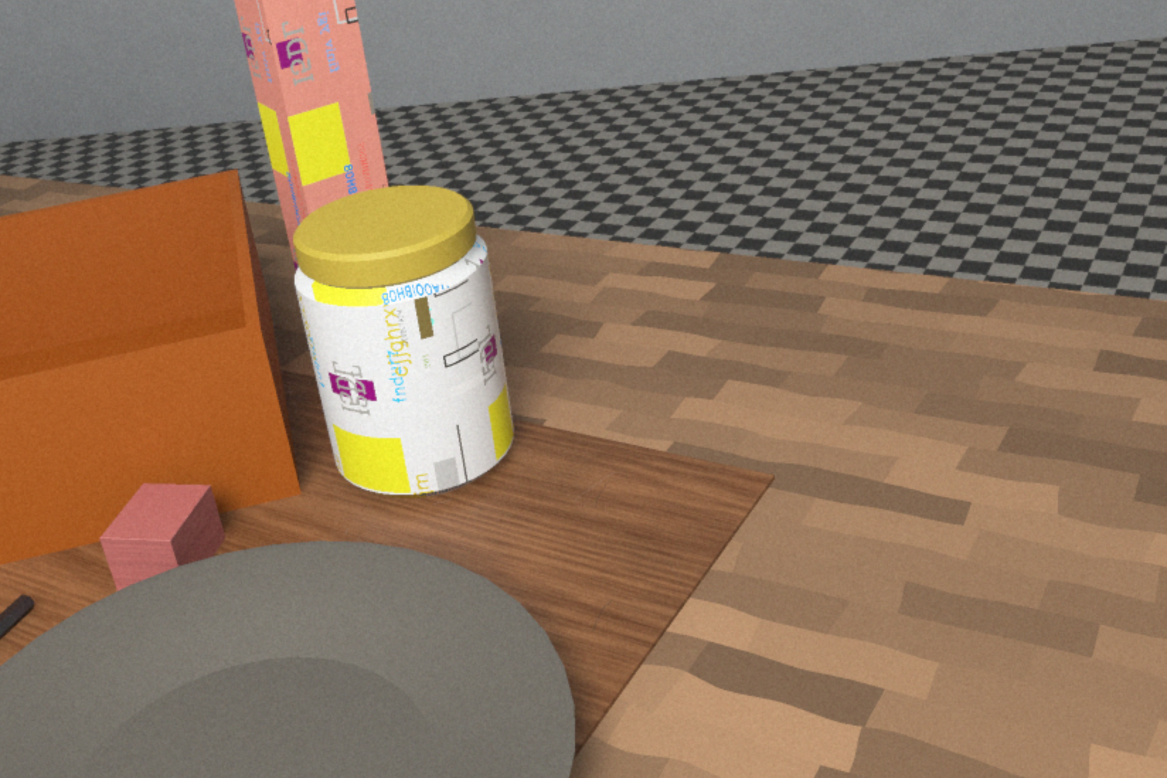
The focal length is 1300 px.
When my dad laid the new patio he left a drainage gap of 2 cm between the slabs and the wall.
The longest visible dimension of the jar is 13 cm.
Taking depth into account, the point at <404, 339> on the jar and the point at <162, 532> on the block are 12 cm apart.
